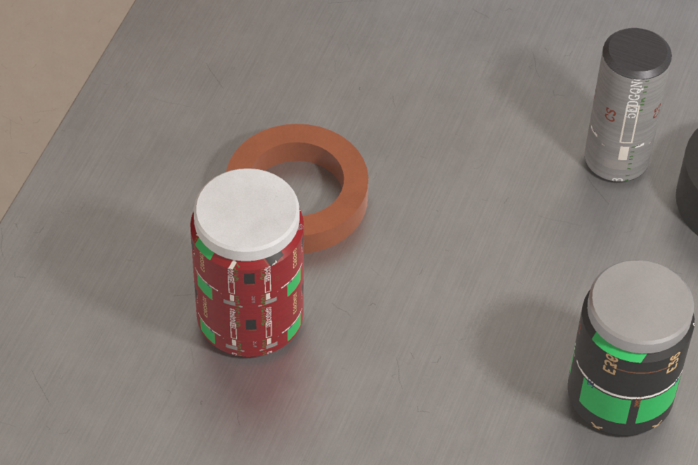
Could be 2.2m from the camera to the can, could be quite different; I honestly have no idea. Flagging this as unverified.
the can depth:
1.6m
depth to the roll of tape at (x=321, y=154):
1.7m
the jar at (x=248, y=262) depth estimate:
1.5m
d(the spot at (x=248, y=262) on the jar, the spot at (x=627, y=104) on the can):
0.3m
